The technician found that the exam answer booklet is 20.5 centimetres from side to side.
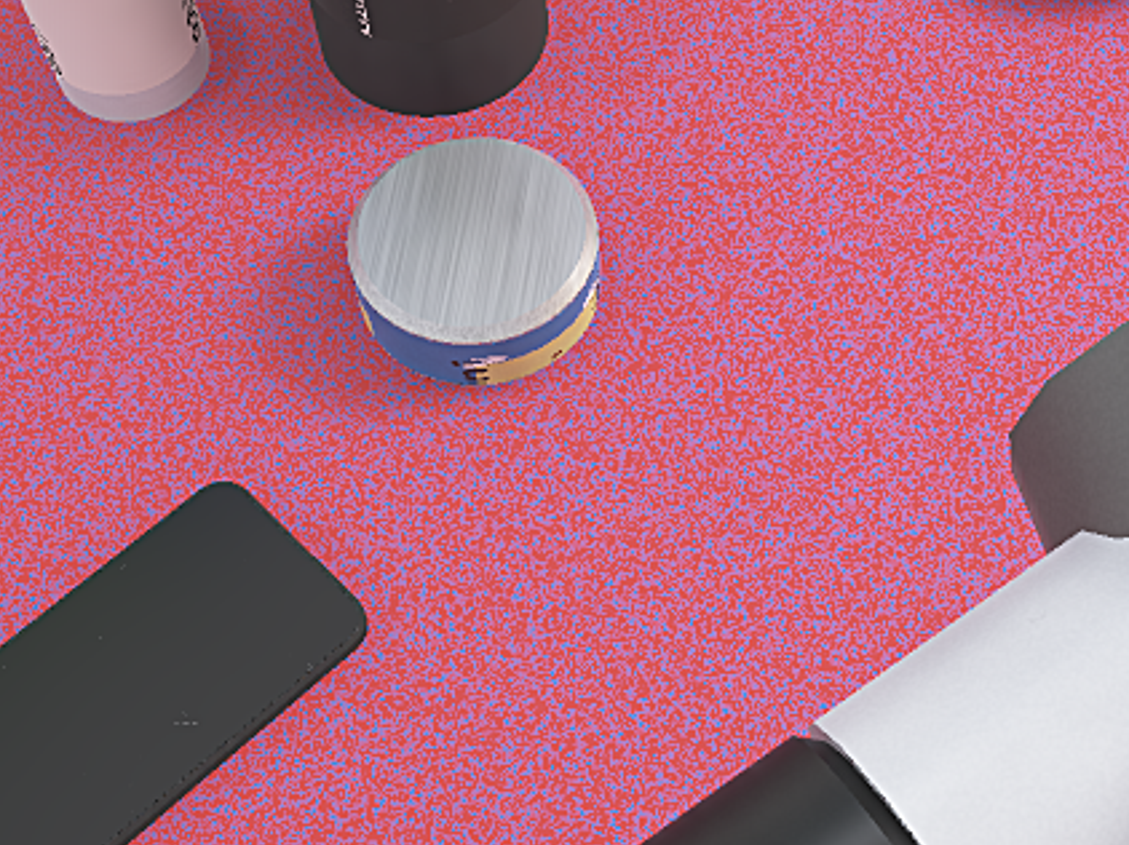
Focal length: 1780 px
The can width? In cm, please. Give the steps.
Distance ~ 59.4 cm
Opposite edges: (349, 260), (597, 260)
Size in pixels = 597 - 349 = 248 px
True size = distance * size in pixels / focal length = 59.4 * 248 / 1780 = 8.3 cm
